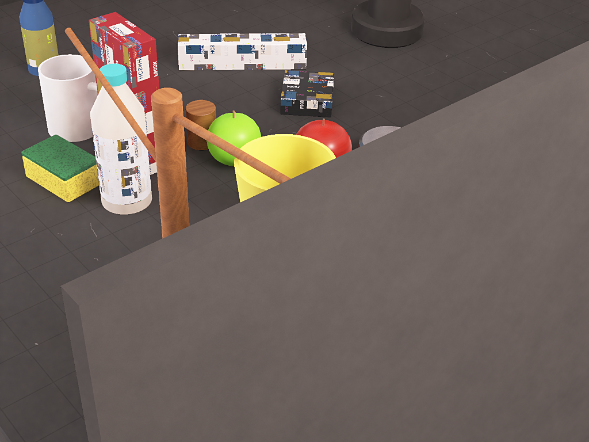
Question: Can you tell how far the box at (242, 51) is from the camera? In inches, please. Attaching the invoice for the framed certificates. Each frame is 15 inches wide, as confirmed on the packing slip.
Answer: 54.7

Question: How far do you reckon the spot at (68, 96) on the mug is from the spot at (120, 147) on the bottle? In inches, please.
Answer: 7.3

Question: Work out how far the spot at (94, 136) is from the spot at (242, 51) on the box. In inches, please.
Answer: 15.6

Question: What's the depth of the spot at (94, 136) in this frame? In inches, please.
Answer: 41.8

